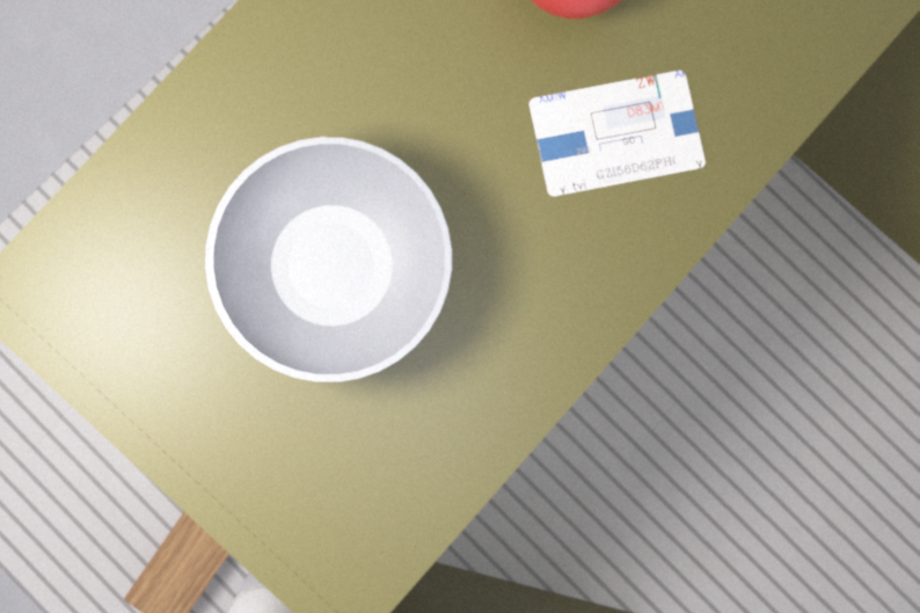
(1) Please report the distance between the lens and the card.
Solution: About 46.7 centimeters.
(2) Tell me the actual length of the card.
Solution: About 8.6 centimeters.
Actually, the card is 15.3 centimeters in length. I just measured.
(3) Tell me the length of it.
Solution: 15.3 centimeters.
